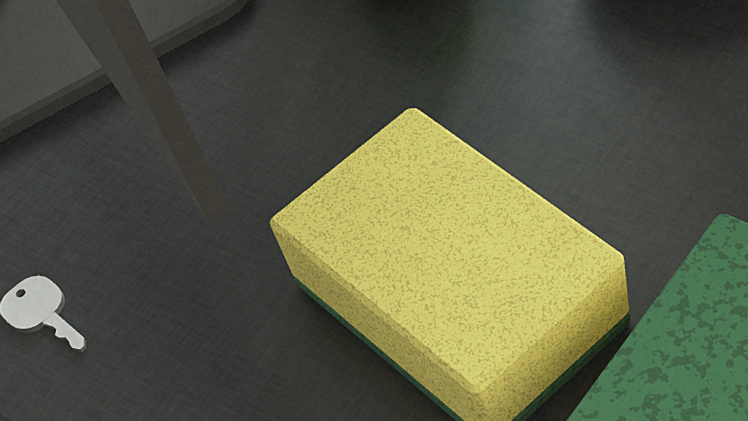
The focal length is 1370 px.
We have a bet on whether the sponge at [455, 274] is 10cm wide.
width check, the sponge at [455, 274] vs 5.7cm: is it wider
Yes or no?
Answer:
yes
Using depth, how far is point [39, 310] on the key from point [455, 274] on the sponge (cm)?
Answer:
17.6
